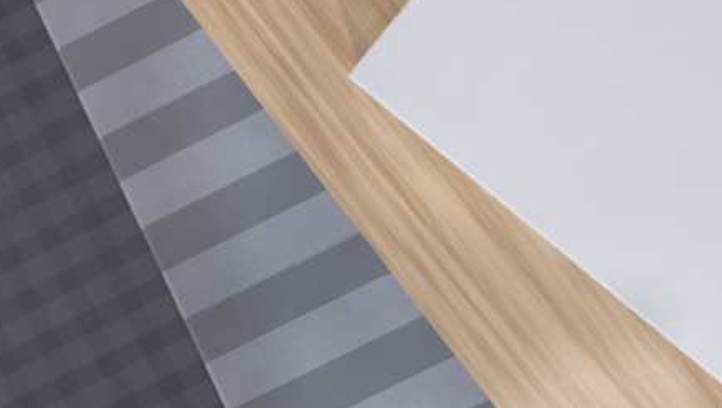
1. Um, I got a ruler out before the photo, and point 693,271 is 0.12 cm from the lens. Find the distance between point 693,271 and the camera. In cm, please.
0.12 cm can't be right. It looks like about 27.7 cm.
